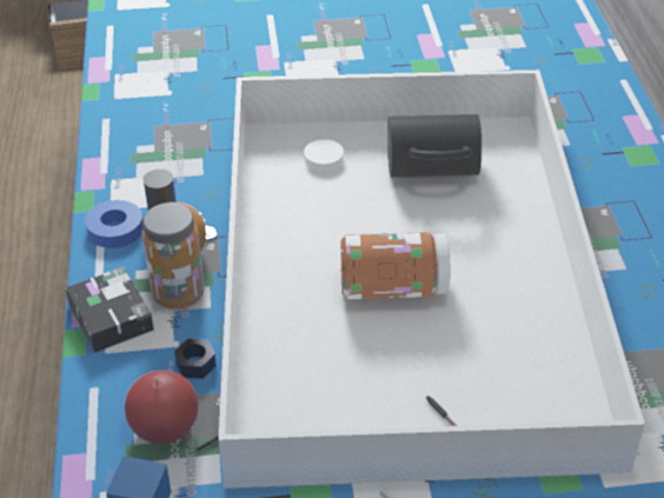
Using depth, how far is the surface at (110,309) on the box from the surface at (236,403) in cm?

18.5

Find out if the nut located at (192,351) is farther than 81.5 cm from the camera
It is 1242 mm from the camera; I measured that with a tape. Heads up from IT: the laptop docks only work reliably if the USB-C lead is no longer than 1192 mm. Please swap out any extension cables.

Yes

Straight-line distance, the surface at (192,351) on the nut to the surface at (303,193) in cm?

29.7

